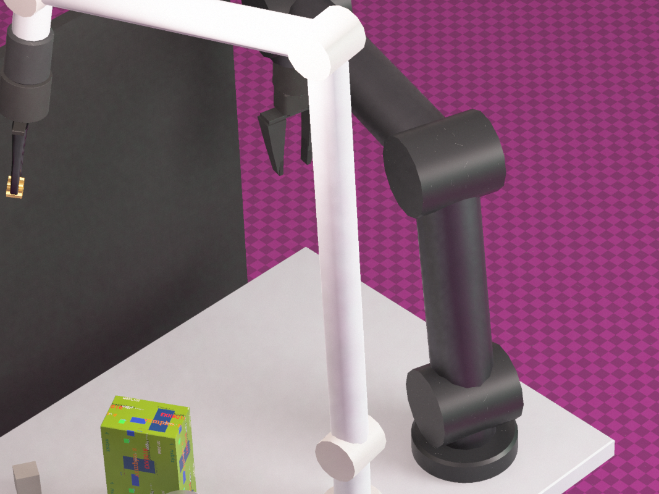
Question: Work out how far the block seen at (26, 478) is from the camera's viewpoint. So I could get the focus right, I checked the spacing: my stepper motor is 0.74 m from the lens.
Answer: 3.78 m

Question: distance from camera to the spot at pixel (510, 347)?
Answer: 5.25 m

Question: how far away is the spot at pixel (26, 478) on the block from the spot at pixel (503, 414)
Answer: 0.61 m

